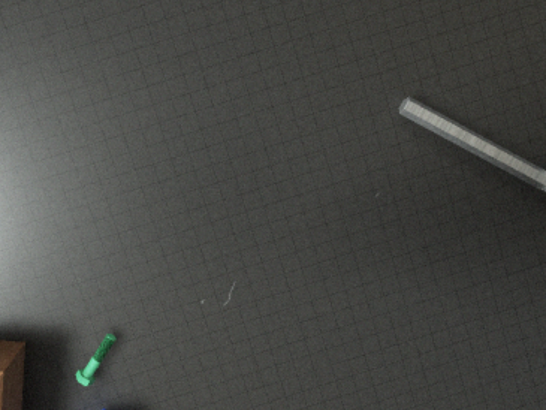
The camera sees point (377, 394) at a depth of 28.8cm.
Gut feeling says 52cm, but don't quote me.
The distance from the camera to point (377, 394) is 28.8cm.
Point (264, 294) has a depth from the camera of 27.2cm.
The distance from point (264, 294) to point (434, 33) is 14.1cm.
